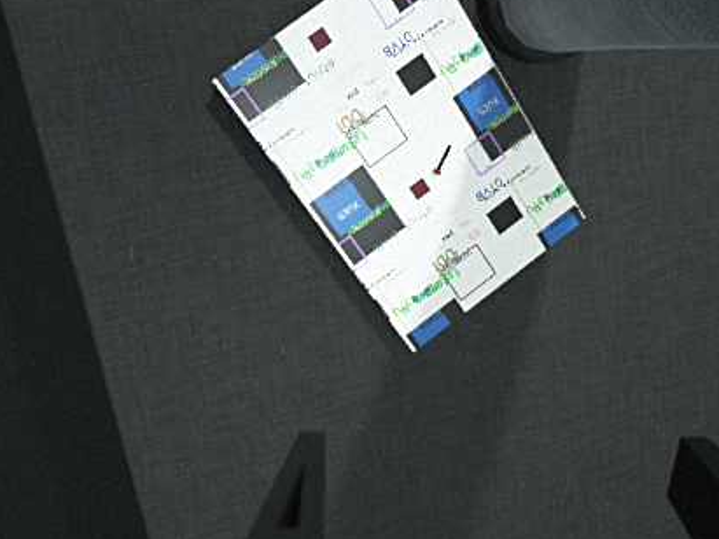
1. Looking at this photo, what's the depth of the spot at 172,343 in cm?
41.7 cm.
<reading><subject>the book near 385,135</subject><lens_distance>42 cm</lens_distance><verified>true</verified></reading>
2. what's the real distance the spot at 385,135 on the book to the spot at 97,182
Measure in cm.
19.9 cm.
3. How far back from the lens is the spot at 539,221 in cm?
46.9 cm.
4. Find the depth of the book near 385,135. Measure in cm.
42 cm.
